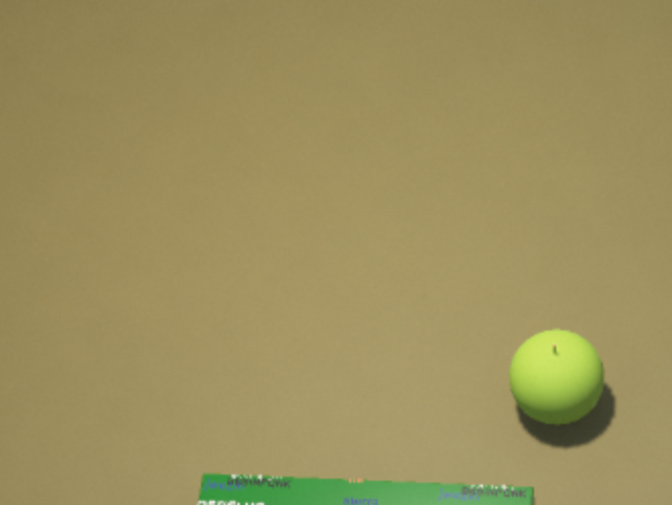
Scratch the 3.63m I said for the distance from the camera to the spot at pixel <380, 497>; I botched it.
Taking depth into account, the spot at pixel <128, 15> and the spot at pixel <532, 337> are 0.51m apart.
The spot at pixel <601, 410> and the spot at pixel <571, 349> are 0.07m apart.
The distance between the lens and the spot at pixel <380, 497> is 1.71m.
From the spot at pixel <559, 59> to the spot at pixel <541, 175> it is 0.12m.
